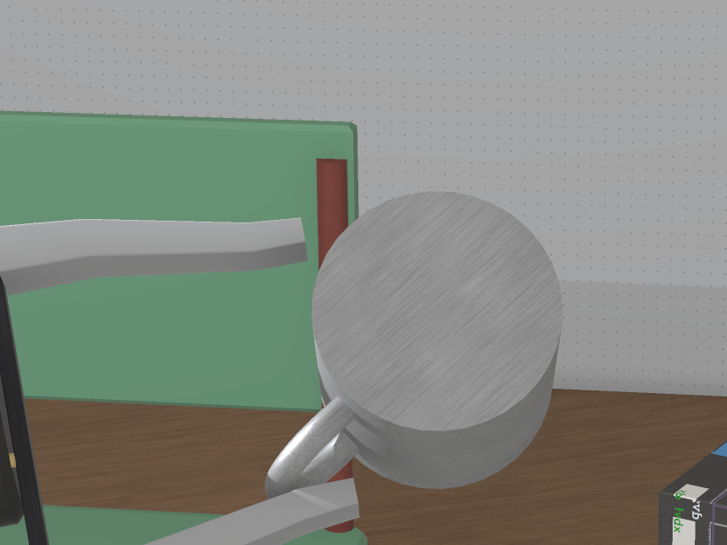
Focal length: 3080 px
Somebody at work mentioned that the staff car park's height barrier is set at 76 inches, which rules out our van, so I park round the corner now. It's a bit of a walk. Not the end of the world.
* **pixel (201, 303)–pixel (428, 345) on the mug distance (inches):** 71.3
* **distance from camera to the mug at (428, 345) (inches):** 40
